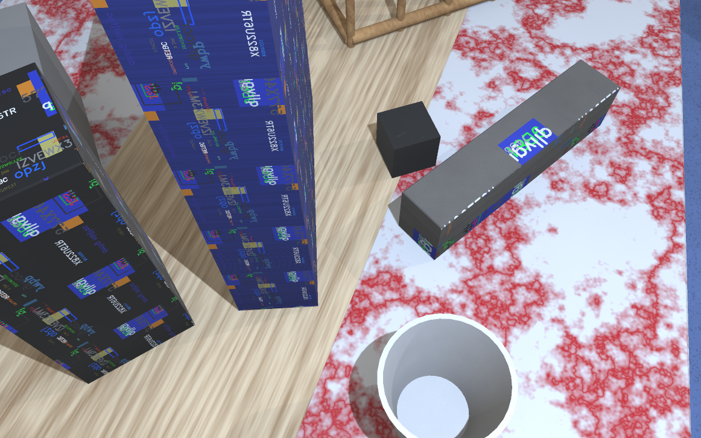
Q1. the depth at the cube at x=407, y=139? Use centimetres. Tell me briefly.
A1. About 43.4 cm from the camera.

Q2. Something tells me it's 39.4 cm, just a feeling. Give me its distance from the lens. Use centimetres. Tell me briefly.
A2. 43.4 cm from the camera.

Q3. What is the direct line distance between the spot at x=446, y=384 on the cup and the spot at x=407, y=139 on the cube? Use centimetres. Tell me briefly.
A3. ~17.5 cm

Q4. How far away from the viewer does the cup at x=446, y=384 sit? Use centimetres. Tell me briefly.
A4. Roughly 37.5 cm from the viewpoint.

